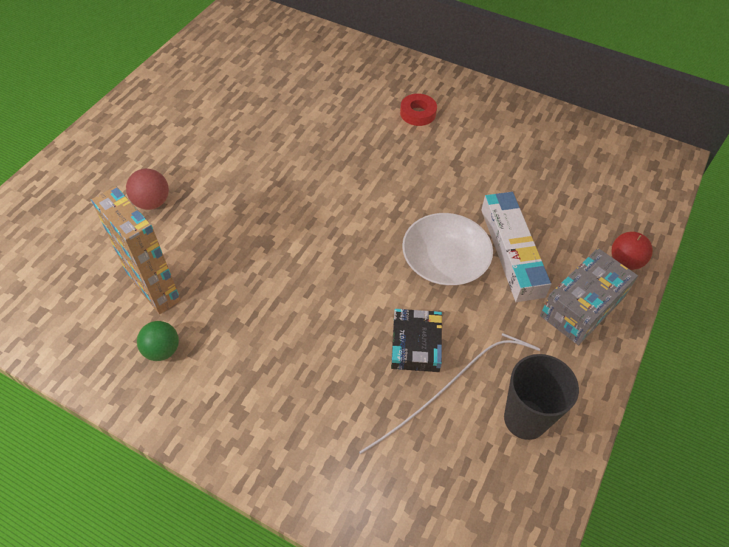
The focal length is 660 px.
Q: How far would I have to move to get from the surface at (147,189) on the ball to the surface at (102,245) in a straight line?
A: About 0.117 m.
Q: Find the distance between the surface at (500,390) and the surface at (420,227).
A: About 0.294 m.
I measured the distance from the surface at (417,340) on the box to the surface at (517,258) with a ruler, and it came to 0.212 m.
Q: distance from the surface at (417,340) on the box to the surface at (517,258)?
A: 0.212 m.
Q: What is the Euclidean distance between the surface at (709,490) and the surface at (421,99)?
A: About 1.1 m.
